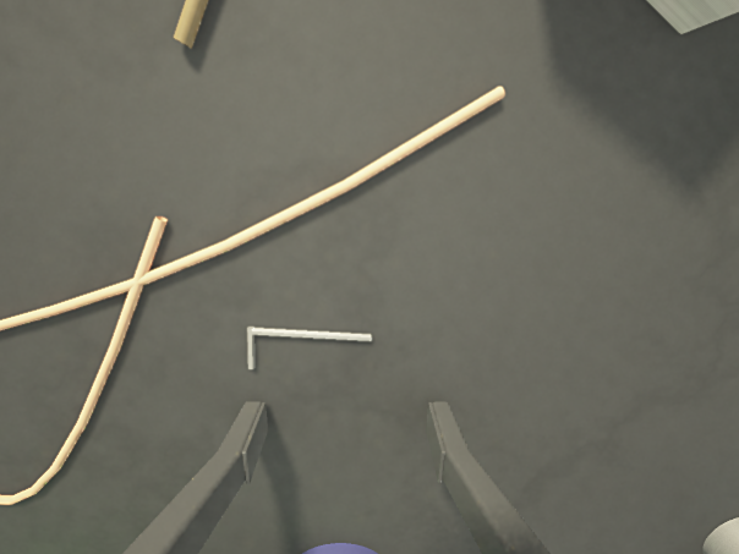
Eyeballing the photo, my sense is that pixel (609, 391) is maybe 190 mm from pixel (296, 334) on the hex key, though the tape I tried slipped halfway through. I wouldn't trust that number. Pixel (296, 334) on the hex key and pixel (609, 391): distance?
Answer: Estimated: 156 mm.
